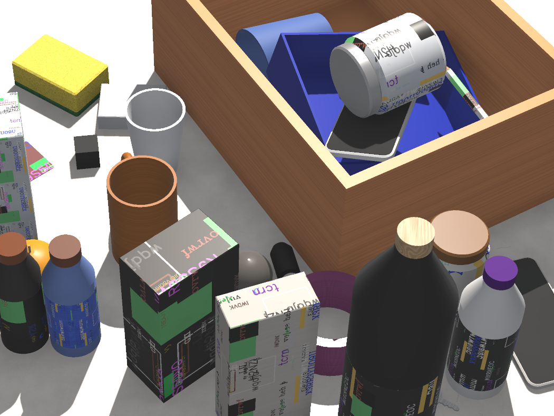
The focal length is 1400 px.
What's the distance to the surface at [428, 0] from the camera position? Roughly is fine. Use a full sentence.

The camera sees the surface at [428, 0] at a depth of 1.6 metres.

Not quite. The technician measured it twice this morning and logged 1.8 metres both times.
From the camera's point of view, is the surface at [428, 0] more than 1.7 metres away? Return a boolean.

true

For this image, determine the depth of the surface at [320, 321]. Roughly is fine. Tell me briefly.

The scene depth at the surface at [320, 321] is 1.6 metres.

